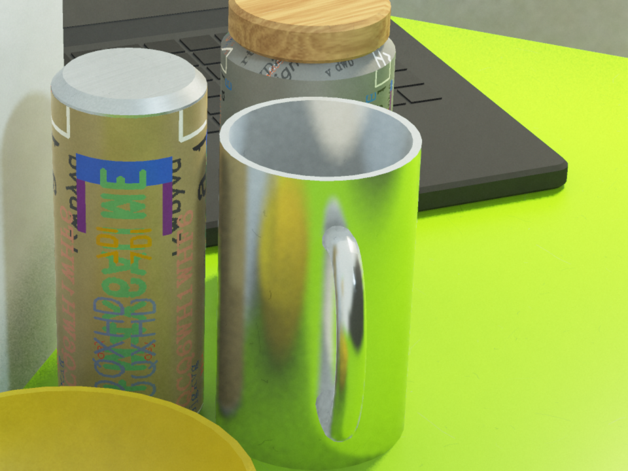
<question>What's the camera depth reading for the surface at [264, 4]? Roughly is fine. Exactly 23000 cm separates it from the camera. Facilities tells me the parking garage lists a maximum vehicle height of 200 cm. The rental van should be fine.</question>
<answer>It looks closer to 81 cm, so I'd double-check that 23000 cm.</answer>
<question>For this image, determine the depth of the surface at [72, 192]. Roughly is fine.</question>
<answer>~73 cm</answer>
